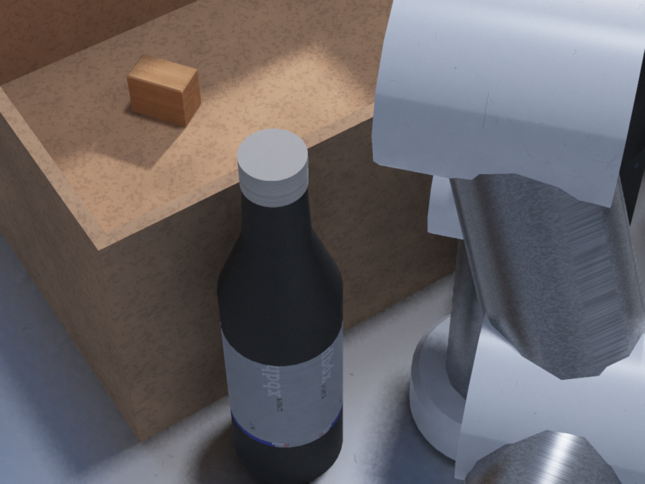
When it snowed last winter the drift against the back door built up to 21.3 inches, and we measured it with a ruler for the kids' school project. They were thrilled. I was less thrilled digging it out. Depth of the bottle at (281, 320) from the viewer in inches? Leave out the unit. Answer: 25.6
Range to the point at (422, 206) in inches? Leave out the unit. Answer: 30.7
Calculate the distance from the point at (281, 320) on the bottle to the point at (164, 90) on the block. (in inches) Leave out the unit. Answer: 11.7
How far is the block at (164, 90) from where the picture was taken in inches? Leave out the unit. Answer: 35.6
